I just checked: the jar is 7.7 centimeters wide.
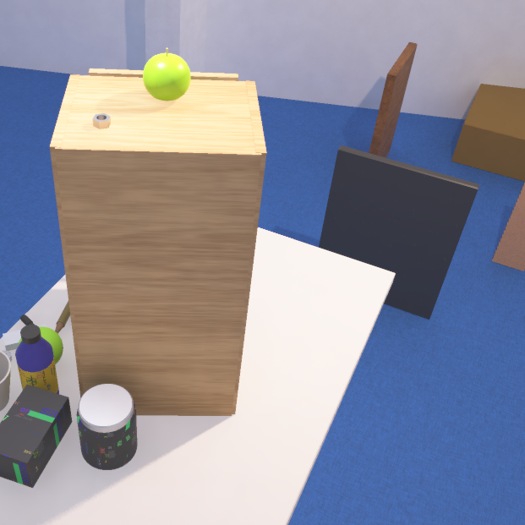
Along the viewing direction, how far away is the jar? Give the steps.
Physical size ≈ 7.7 cm (given)
Endpoints: (78, 428), (136, 425)
Size in the image = √((136 − 78)² + (428 − 425)²) = 58 px
Focal length ≈ 680 px
Distance = focal length × physical size ÷ size in the image = 680 × 7.7 ÷ 58 = 90.3 cm
